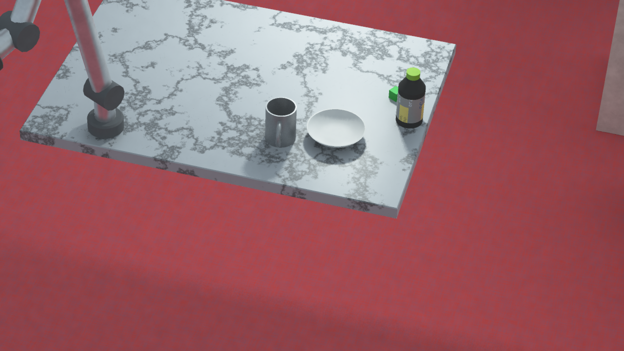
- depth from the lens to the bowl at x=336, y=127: 3.77 metres
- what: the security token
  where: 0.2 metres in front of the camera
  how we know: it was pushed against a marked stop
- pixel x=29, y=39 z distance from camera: 3.37 metres
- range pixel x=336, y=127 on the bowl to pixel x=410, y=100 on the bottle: 0.18 metres
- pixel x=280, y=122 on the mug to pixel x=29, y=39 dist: 0.59 metres
